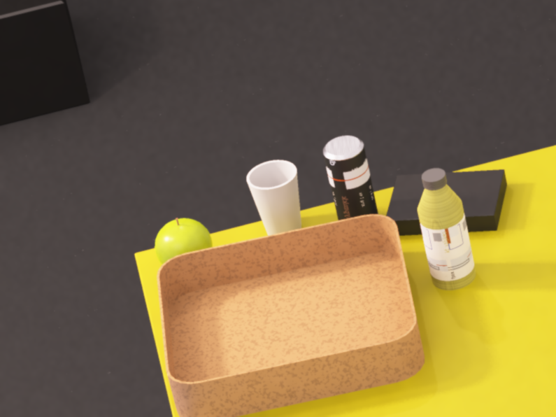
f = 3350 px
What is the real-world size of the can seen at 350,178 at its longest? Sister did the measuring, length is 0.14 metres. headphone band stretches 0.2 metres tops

0.14 metres.

